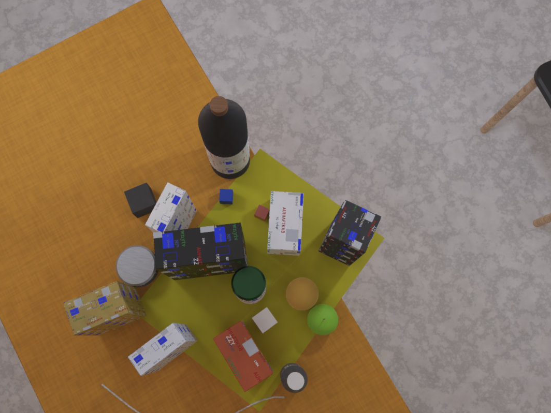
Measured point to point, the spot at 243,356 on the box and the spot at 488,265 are 1.212 m apart.
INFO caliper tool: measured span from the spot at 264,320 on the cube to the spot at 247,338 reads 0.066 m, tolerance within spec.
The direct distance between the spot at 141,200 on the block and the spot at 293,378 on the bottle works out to 0.481 m.
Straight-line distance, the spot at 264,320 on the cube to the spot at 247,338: 0.066 m.
